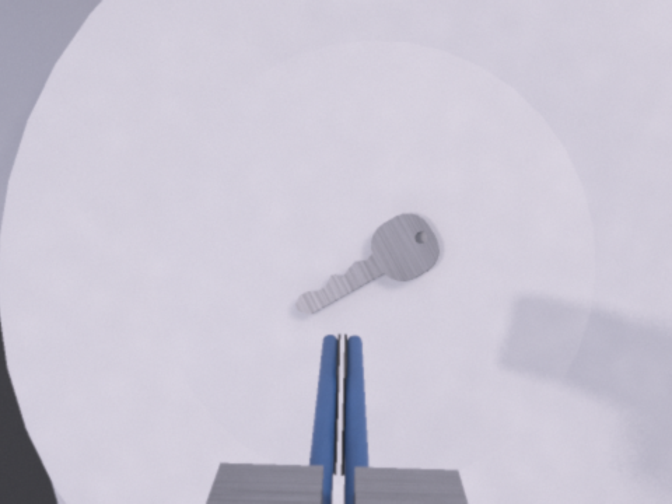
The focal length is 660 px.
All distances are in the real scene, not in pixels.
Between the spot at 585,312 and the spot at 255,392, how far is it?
Roughly 11.3 centimetres.

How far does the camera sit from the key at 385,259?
Roughly 21.8 centimetres.

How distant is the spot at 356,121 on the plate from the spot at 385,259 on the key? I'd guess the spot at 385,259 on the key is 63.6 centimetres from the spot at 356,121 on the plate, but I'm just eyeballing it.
Roughly 4.9 centimetres.

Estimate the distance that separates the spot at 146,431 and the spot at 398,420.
Roughly 8.9 centimetres.

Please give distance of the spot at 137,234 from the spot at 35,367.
Roughly 6 centimetres.

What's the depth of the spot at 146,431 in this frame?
Roughly 23.1 centimetres.

